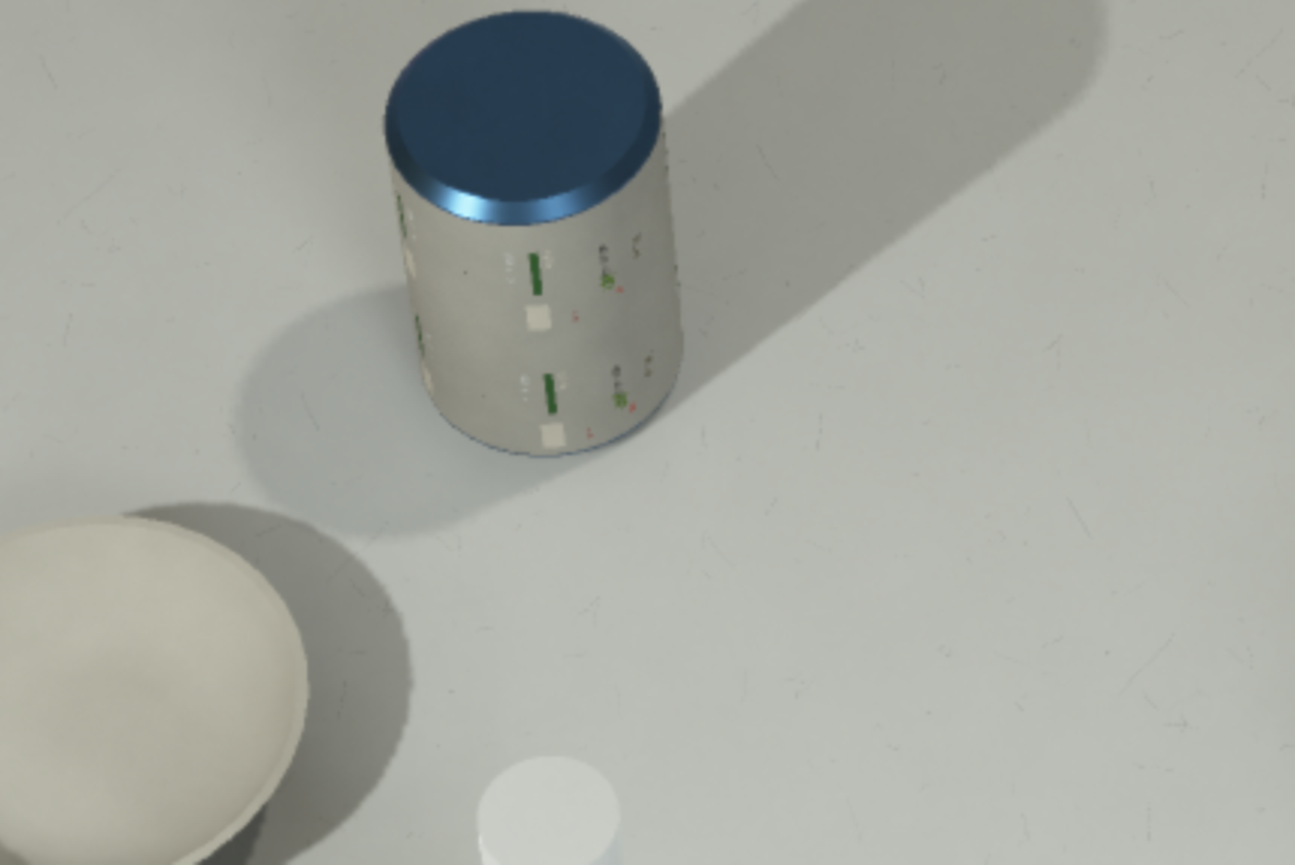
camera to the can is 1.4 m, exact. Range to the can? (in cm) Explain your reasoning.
Distance ~ 140.0 cm (as stated)
So the depth is 140.0 cm.
